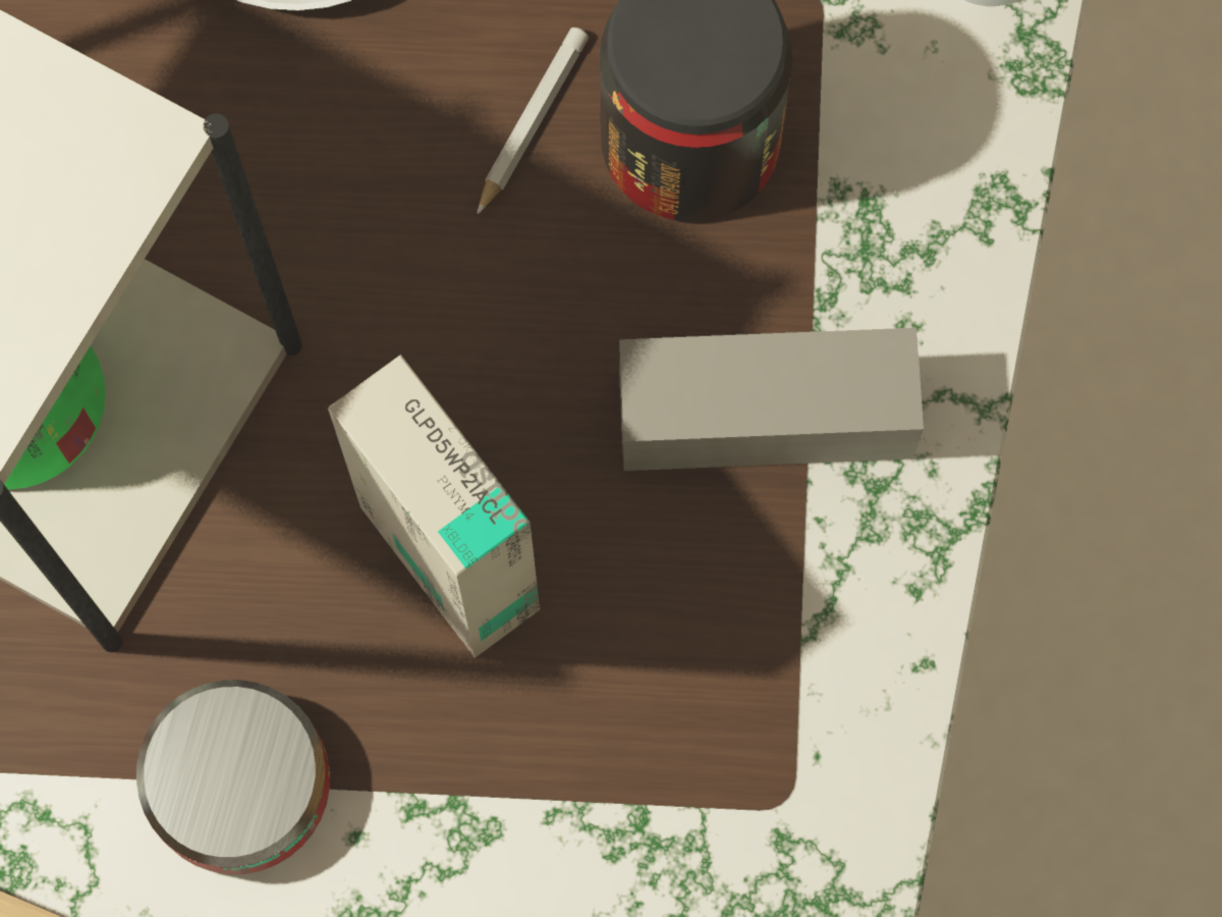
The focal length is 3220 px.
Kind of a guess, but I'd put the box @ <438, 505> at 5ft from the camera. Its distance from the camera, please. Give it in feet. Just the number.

4.4

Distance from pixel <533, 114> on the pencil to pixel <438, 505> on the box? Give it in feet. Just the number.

1

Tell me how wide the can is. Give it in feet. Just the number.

0.3

